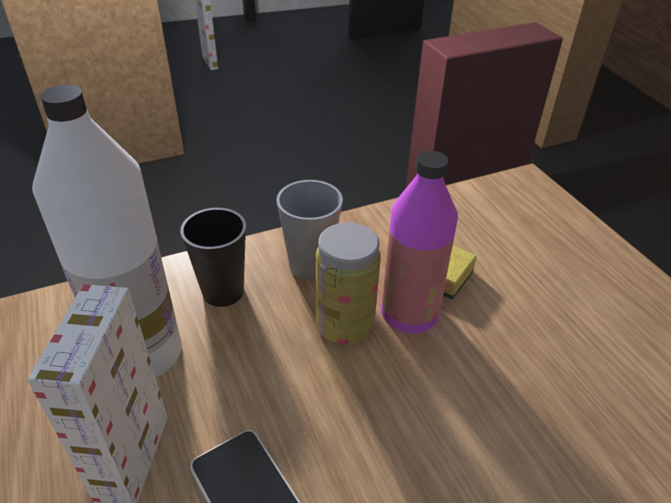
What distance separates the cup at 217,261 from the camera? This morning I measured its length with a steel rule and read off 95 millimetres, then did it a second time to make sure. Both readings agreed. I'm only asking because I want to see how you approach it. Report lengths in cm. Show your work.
True size = 9.5 cm (as stated)
Opposite edges: (213, 208), (213, 305)
Apparent size = 305 − 208 = 97 px
Focal length ≈ 600 px
Distance from the camera = focal length × true size ÷ apparent size = 600 × 9.5 ÷ 97 = 58.8 cm
